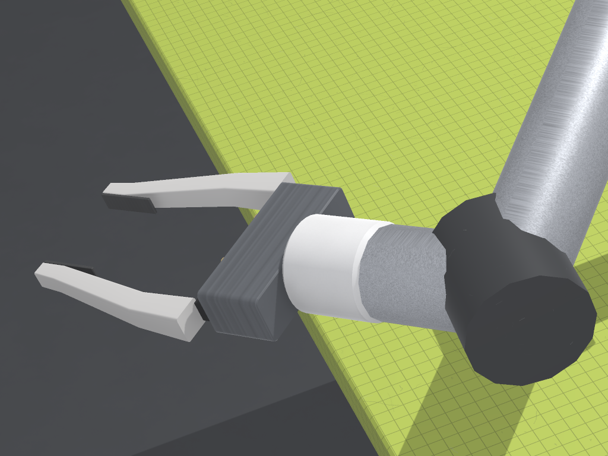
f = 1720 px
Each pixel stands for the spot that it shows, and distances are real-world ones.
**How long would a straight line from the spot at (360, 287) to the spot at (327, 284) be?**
19 mm

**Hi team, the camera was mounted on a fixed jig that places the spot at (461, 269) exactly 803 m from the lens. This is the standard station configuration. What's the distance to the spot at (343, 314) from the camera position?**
863 mm

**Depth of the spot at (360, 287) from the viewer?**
844 mm

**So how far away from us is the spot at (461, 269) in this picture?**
Roughly 803 mm. The 803 m figure must have the wrong number or unit.

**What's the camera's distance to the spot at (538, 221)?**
809 mm

